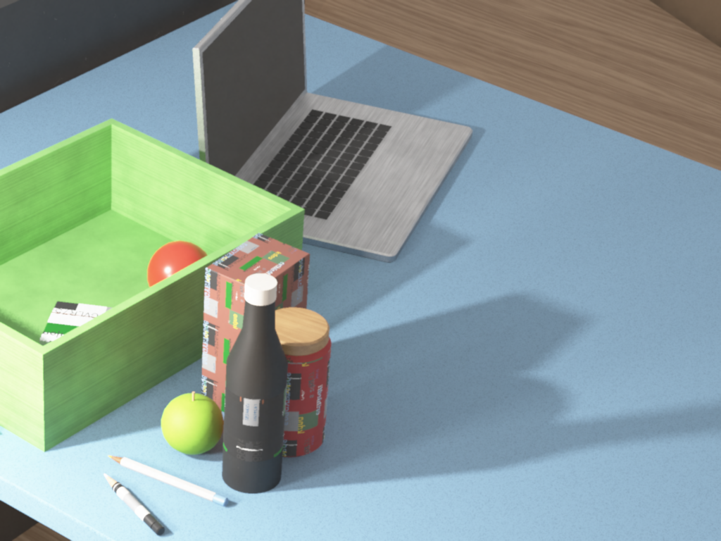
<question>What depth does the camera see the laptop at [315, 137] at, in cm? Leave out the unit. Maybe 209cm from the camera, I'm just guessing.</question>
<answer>266</answer>
